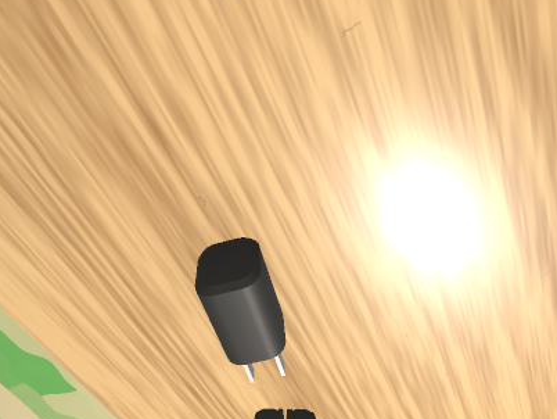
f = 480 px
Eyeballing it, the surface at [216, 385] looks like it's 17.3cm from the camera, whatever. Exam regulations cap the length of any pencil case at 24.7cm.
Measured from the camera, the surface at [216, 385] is 22.1cm away.
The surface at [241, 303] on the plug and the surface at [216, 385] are 8.4cm apart.
